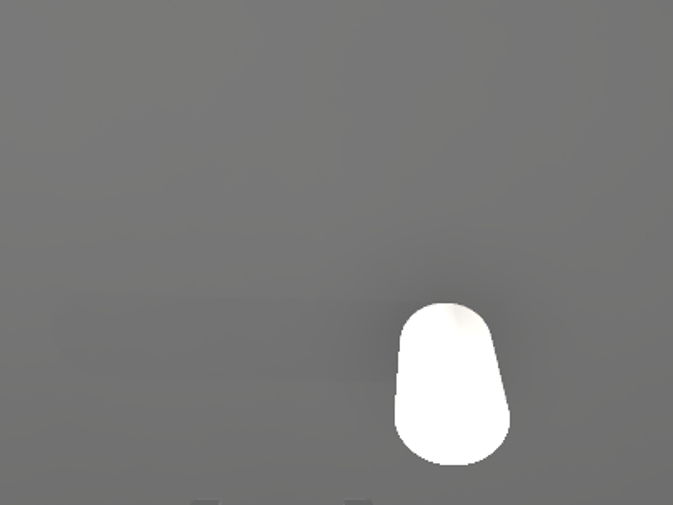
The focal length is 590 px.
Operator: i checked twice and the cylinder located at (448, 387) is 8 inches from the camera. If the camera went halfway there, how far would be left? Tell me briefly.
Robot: That comes to 4 inches.
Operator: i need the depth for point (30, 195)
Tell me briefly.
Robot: The camera is 10.4 inches from point (30, 195).
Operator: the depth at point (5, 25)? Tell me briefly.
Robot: The depth is 9.5 inches.
